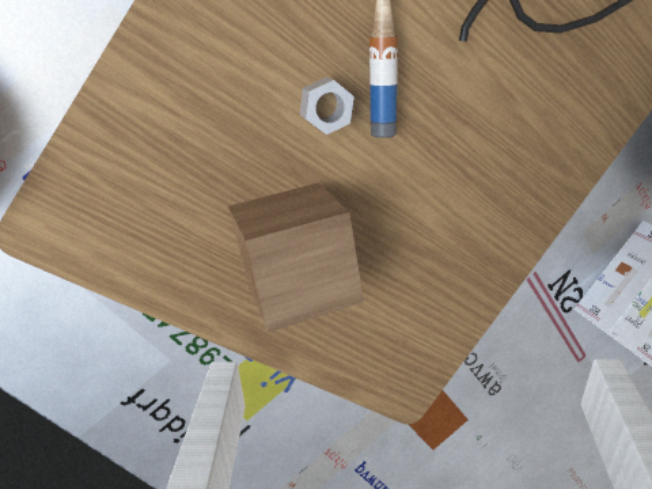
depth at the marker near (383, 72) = 32 cm
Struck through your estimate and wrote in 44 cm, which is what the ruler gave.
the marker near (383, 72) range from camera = 44 cm
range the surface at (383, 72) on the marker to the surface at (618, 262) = 34 cm
